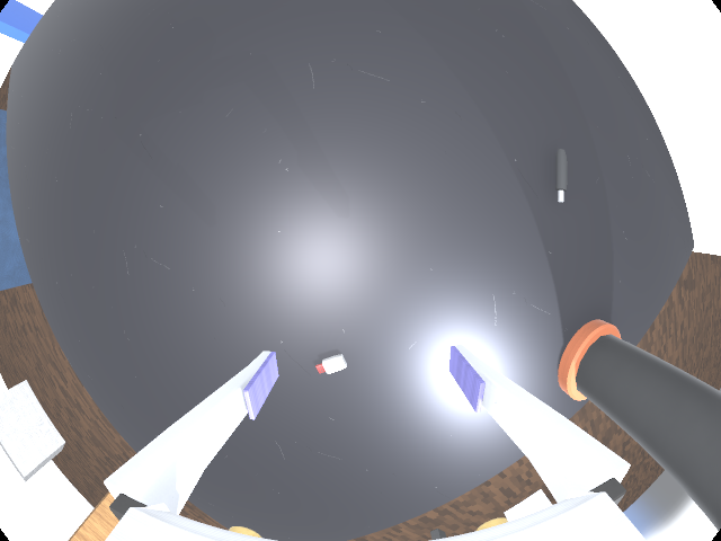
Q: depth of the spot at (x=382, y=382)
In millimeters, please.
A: 222 millimetres
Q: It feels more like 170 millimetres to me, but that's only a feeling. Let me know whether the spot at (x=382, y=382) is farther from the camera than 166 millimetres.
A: Yes
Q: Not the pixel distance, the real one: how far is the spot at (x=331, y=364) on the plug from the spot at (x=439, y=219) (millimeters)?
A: 143 millimetres
